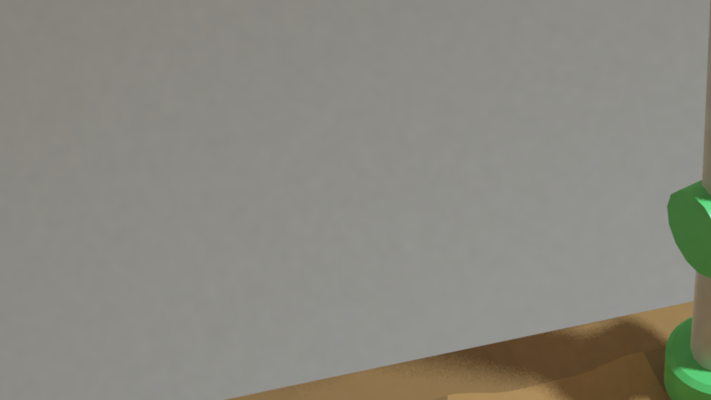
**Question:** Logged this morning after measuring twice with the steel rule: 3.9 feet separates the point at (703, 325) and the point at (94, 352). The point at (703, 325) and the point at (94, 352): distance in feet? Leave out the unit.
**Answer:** 3.9

